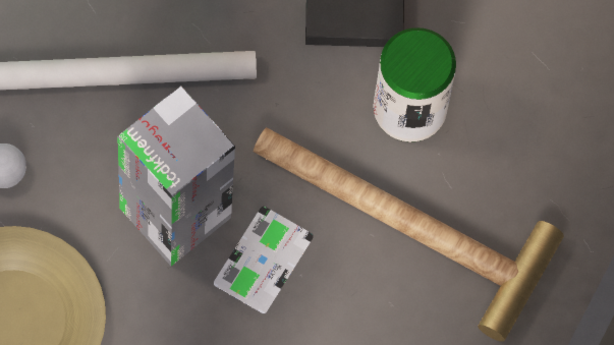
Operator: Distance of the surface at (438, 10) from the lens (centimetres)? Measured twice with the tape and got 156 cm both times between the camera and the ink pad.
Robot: 362 cm
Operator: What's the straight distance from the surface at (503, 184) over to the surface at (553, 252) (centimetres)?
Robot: 8 cm
